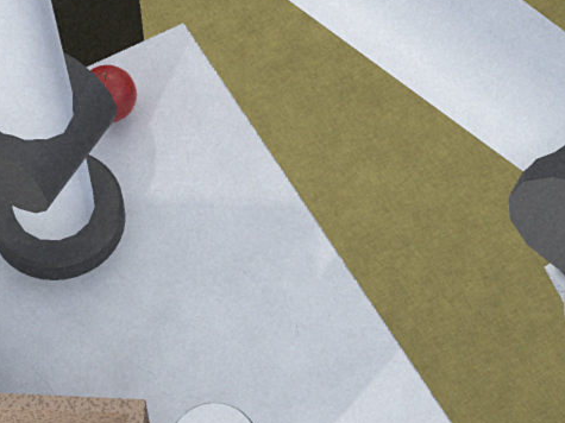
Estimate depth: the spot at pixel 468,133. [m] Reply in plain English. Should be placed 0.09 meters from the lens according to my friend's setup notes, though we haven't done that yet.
The camera is separated from the spot at pixel 468,133 by 2.5 meters.

